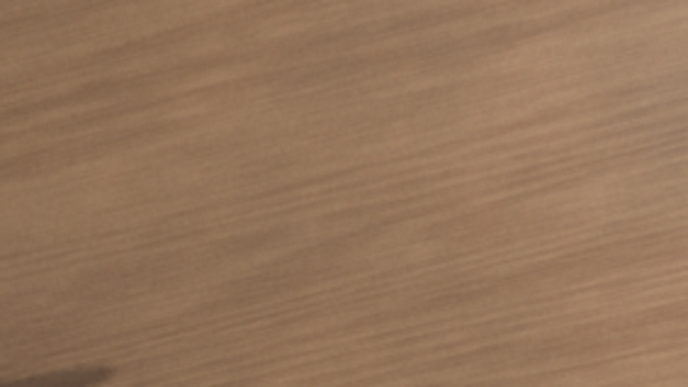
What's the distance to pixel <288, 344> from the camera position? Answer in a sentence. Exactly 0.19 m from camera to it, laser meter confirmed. Pixel <288, 344> is at a depth of 0.19 m.
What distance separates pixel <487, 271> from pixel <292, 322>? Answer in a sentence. The 3D distance between pixel <487, 271> and pixel <292, 322> comes to 0.063 m.
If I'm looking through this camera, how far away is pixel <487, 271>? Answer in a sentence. In camera coordinates, pixel <487, 271> has a depth of 0.179 m.
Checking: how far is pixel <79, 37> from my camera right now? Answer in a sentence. The range from the camera to pixel <79, 37> is 0.165 m.
